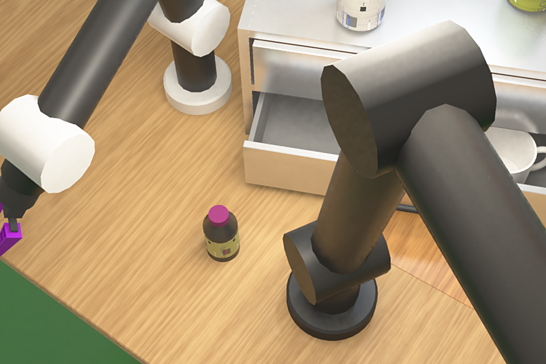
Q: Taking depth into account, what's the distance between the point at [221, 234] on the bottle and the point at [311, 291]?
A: The distance is about 194 mm.
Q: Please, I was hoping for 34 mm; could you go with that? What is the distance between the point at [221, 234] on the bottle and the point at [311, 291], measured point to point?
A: Straight line: 194 mm.
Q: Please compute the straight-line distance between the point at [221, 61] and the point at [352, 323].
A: 528 mm
